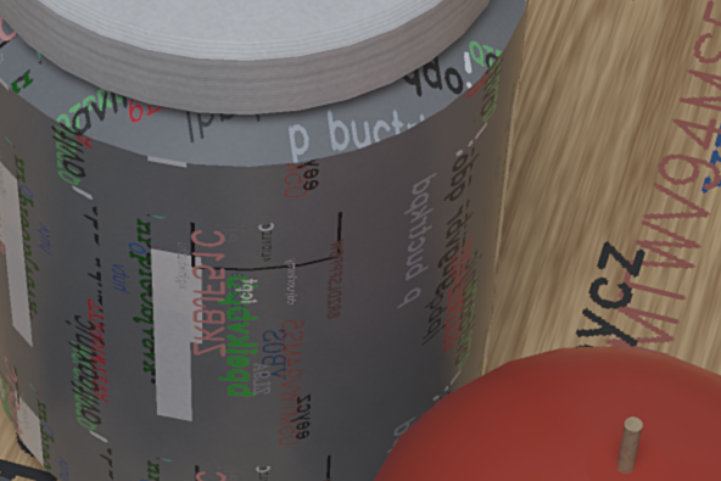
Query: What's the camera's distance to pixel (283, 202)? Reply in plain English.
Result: Maybe 40.1 cm.
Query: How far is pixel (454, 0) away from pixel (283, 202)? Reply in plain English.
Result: Roughly 3.8 cm.
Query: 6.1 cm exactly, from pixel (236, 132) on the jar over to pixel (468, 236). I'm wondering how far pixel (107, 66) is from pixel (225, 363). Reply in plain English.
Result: It comes to 6.6 cm.
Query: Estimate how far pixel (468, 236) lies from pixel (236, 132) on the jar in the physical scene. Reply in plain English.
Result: No need to estimate: it's 6.1 cm.
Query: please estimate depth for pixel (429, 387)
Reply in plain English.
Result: 49.4 cm from the camera.
